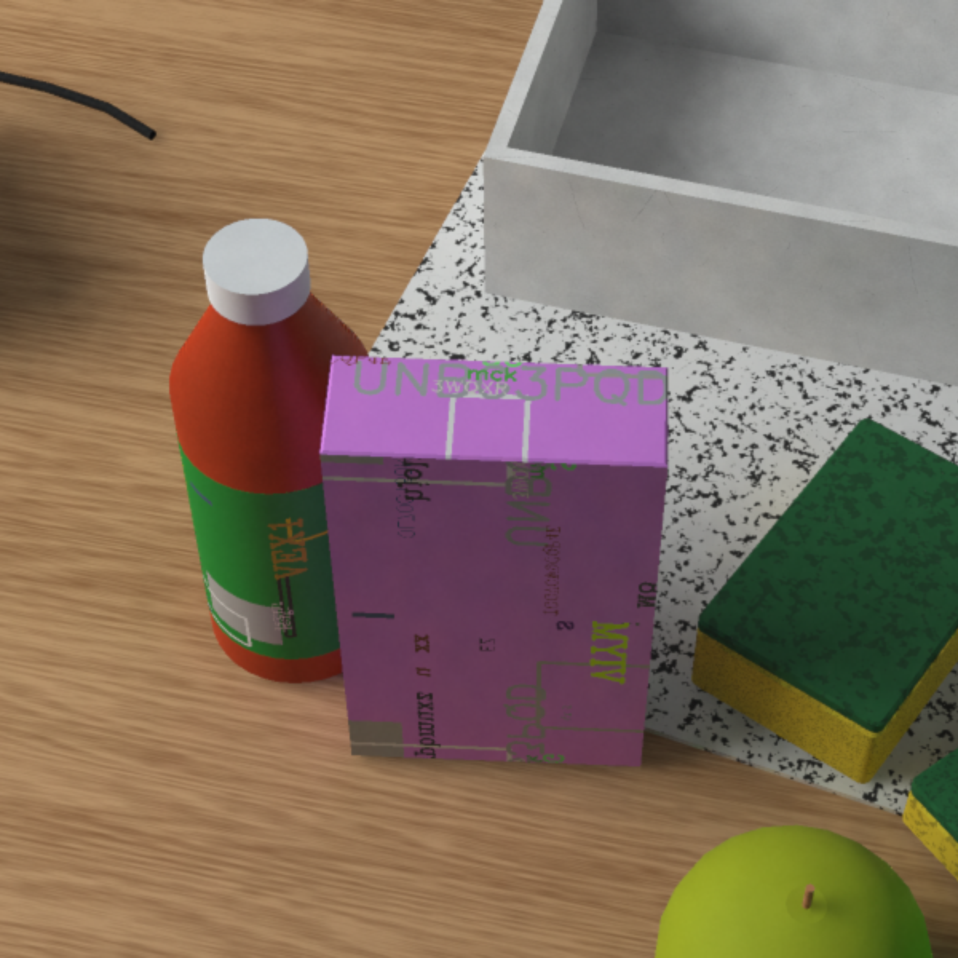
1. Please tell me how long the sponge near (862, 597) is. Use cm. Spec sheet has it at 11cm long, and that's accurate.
11
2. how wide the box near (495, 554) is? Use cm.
9.3
